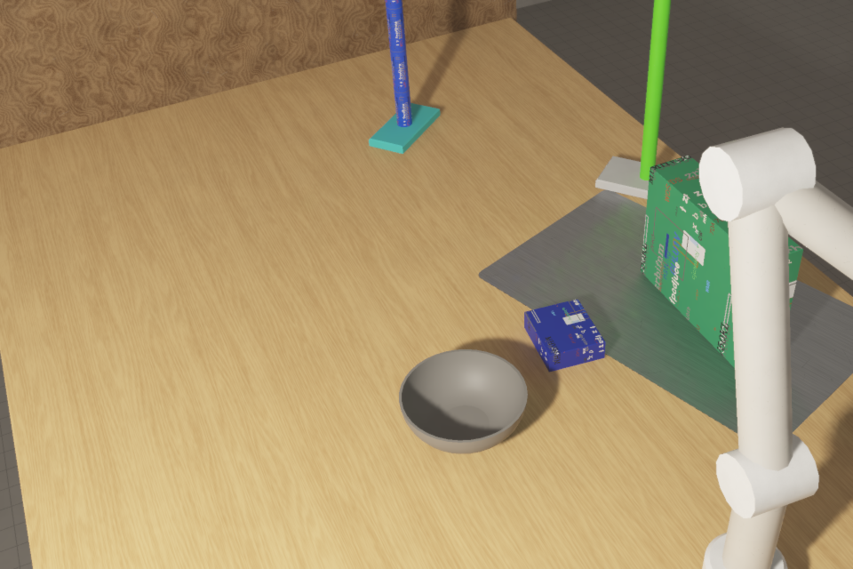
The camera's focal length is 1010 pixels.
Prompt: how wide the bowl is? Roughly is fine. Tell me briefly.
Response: 5 inches wide.

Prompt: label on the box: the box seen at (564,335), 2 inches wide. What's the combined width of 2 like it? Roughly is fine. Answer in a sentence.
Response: That comes to 4 inches.

